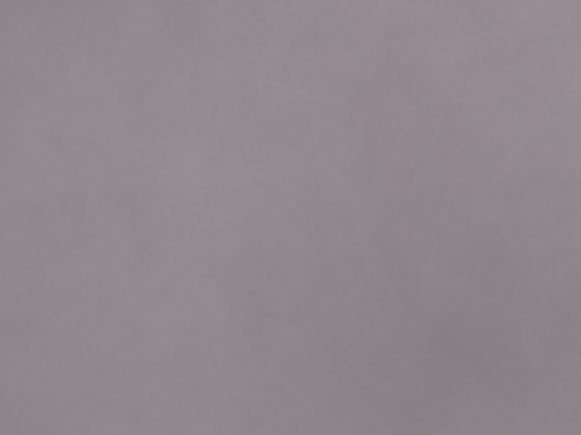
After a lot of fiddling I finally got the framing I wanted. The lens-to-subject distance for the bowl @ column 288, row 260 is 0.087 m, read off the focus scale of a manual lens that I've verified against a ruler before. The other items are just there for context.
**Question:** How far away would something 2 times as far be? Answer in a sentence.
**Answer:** That comes to 0.174 m.

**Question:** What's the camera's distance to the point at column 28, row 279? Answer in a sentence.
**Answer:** The depth is 0.069 m.

